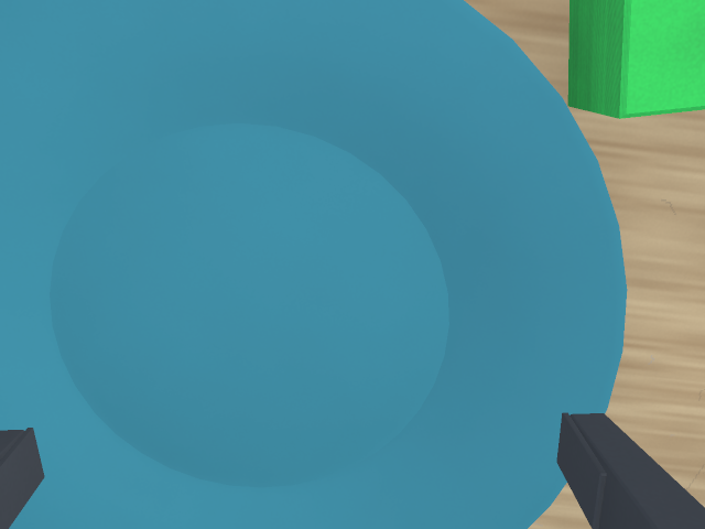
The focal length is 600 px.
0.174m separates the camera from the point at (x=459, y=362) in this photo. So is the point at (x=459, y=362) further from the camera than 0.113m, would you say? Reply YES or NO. YES.
